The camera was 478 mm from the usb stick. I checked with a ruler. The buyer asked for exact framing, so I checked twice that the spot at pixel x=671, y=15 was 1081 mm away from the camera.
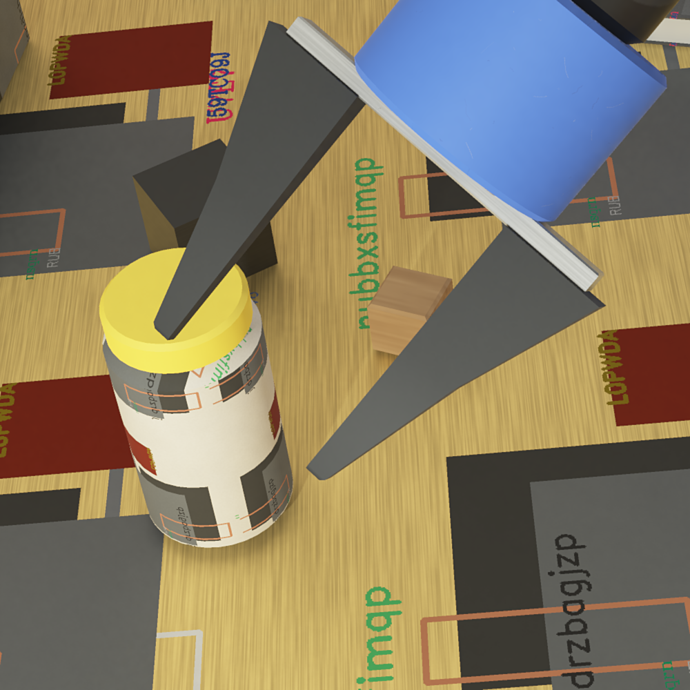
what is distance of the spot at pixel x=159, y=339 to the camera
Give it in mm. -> 774 mm.
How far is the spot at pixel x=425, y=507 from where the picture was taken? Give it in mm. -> 866 mm.
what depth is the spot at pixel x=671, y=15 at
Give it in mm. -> 1081 mm.
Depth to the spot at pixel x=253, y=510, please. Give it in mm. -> 846 mm.
